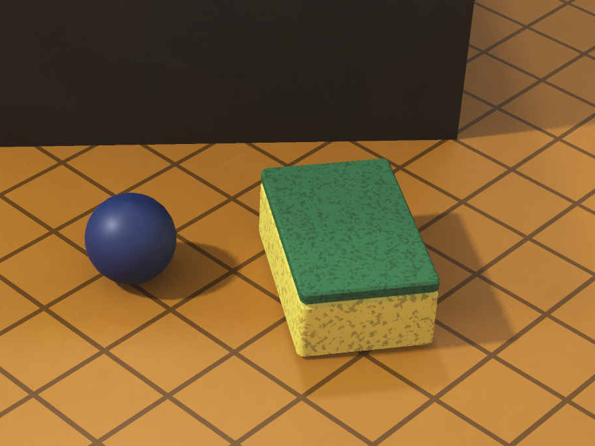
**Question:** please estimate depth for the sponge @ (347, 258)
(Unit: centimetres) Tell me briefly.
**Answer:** Depth: 71 cm.

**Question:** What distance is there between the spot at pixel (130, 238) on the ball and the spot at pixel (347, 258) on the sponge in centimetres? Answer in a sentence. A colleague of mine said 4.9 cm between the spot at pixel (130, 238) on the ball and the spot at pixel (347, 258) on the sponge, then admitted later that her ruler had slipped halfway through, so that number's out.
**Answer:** It's about 9.2 cm.

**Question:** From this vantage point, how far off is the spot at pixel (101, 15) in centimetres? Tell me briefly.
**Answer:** Maybe 78.6 cm.

